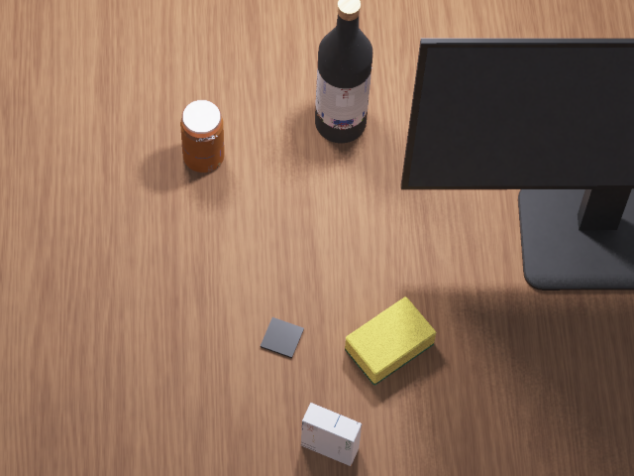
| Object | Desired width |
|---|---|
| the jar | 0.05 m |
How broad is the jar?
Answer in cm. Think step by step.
Distance from the camera ≈ 266.9 cm
Edges: (182, 137), (223, 135)
Apparent span = √((223 - 182)² + (137 - 135)²) = 41 px
Focal length ≈ 1900 px
Physical span = distance from the camera · apparent span / focal length = 266.9 · 41 / 1900 = 5.8 cm
